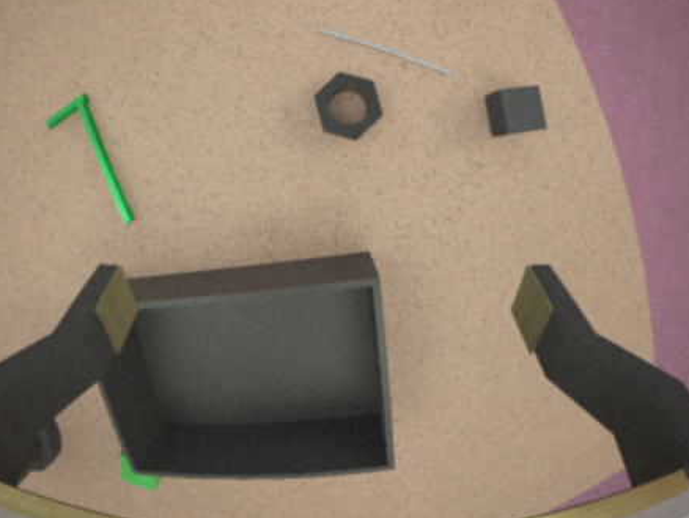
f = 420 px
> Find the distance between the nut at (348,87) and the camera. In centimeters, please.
20.4
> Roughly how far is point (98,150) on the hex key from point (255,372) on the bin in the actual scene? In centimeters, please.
16.7
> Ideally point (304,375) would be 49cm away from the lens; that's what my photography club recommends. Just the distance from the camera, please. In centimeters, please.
24.9
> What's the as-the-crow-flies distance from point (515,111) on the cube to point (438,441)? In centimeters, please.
21.7
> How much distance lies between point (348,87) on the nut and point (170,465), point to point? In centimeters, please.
23.8
